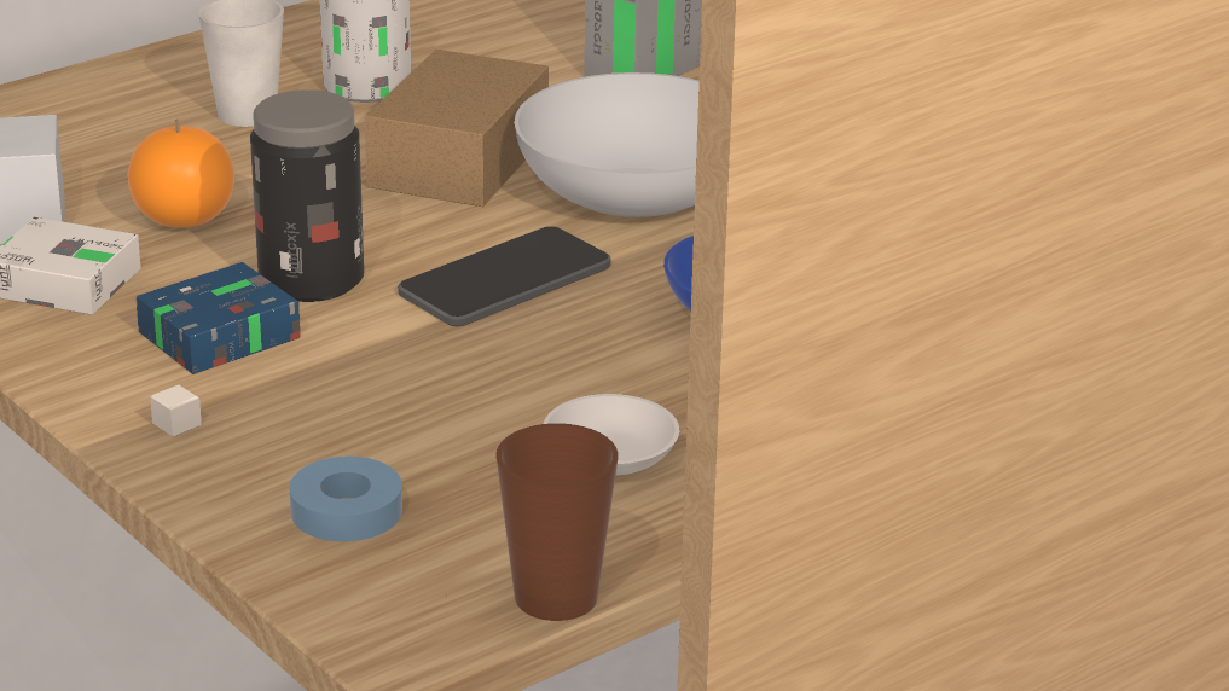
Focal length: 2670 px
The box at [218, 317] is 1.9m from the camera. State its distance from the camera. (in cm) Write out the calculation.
Distance from the camera = 190.0 cm (from the question)
No estimate is needed, so the answer is 190.0 cm.
